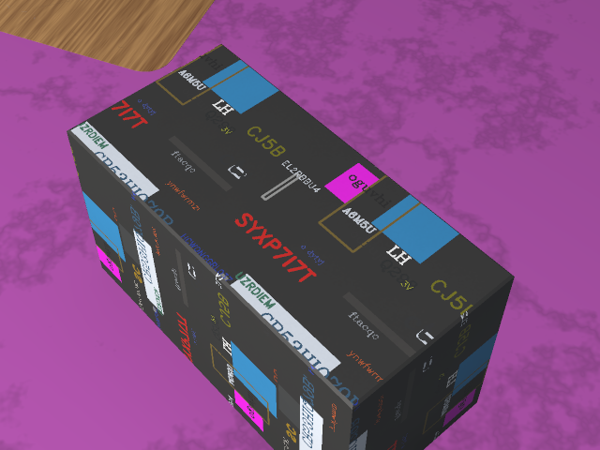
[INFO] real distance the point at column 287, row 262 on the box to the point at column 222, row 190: 1.2 inches
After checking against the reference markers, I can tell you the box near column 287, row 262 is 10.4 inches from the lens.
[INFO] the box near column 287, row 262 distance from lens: 10.4 inches
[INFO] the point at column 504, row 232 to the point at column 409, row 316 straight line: 4.7 inches
